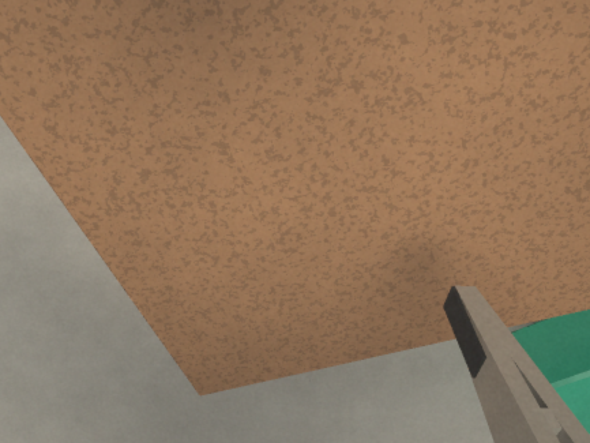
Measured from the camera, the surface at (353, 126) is 10.8 centimetres away.
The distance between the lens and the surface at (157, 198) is 11.3 centimetres.
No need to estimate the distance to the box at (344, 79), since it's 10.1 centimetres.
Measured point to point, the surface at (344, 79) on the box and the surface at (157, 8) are 3.6 centimetres apart.
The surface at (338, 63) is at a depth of 9.9 centimetres.
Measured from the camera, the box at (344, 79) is 10.1 centimetres away.
